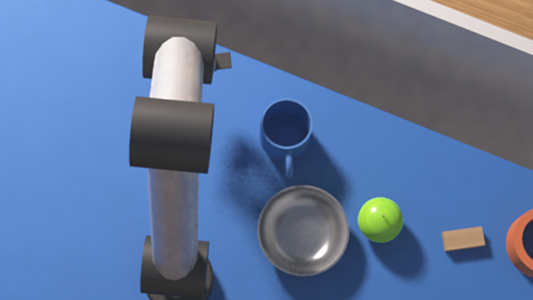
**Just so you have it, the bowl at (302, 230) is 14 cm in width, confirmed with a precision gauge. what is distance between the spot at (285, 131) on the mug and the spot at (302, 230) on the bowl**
16 cm.

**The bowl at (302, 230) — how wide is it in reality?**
14 cm.

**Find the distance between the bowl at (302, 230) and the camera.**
187 cm.

